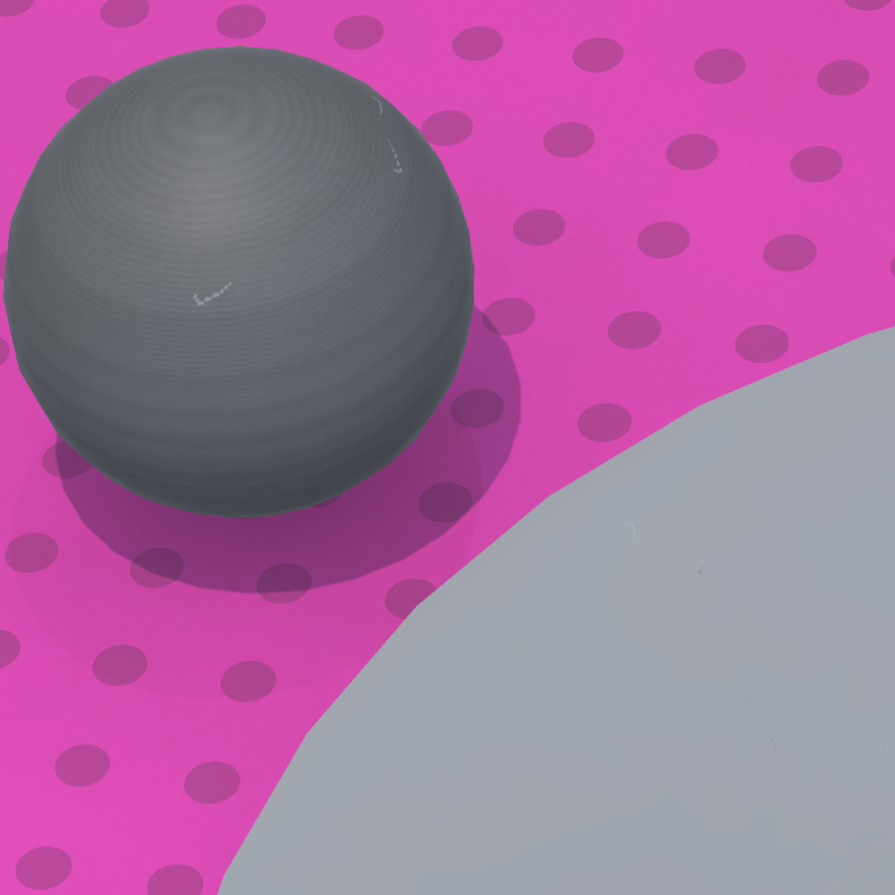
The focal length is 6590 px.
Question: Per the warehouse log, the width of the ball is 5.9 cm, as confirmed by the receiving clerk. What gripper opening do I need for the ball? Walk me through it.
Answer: True span ≈ 5.9 cm, as given
Answer: 5.9 cm
